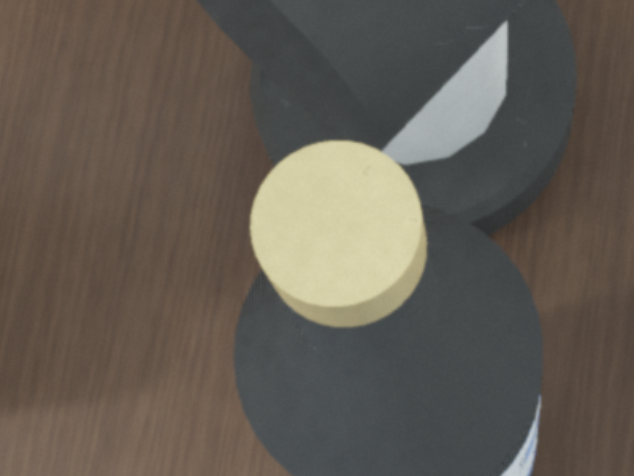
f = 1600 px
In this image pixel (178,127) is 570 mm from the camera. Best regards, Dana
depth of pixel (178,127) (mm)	570
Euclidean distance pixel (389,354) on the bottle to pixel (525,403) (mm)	65
